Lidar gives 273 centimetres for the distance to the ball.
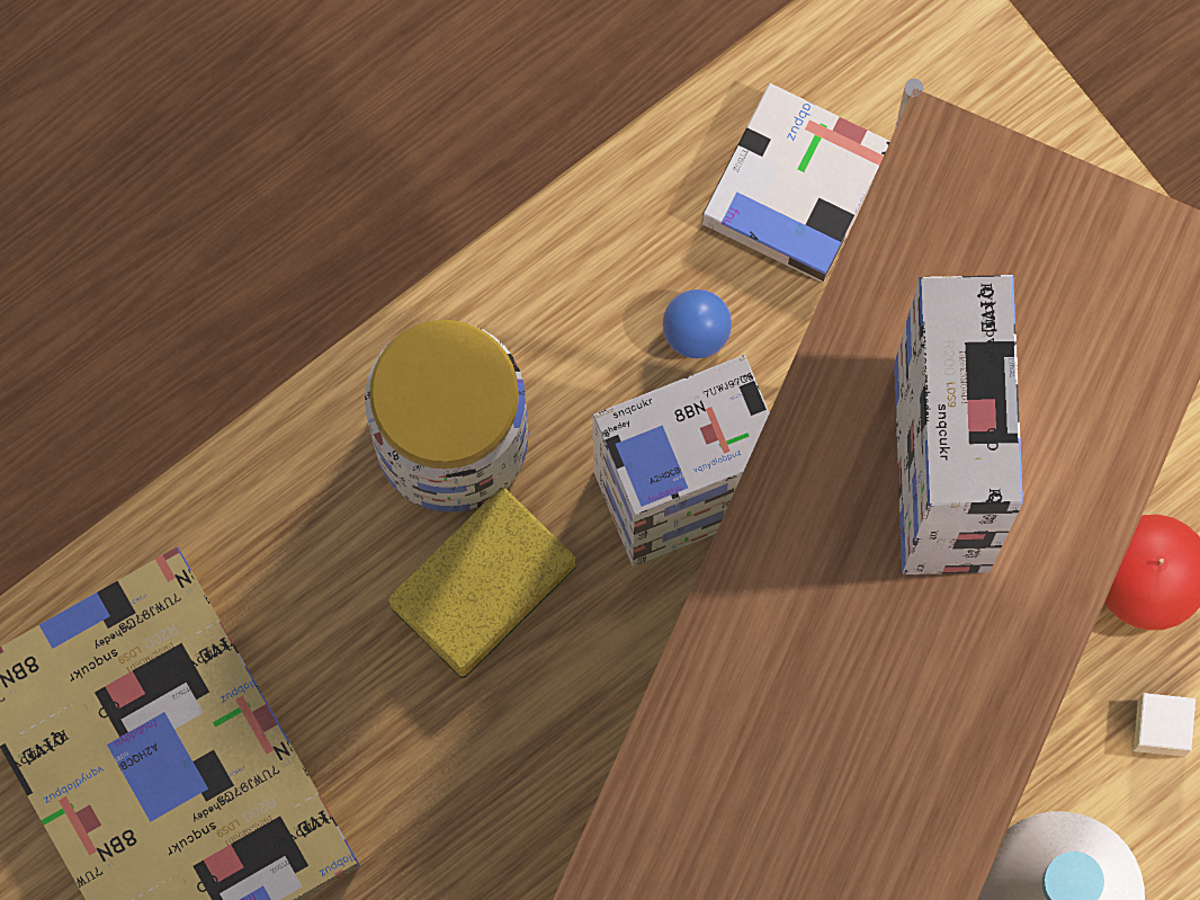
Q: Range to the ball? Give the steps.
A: Distance from the camera = 273.0 cm (your figure)
No estimate is needed, so the answer is 273.0 cm.
